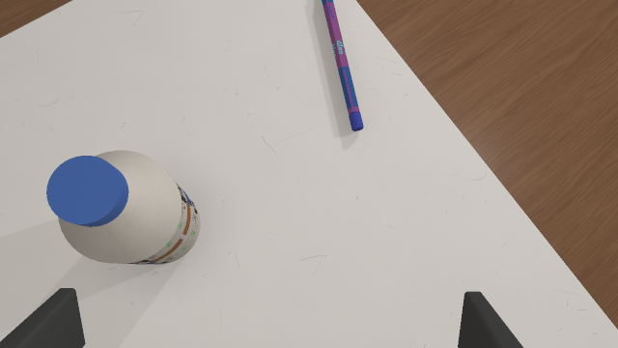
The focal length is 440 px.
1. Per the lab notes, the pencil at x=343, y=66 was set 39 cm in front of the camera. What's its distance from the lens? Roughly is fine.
39 cm
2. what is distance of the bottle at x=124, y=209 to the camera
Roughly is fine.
21 cm
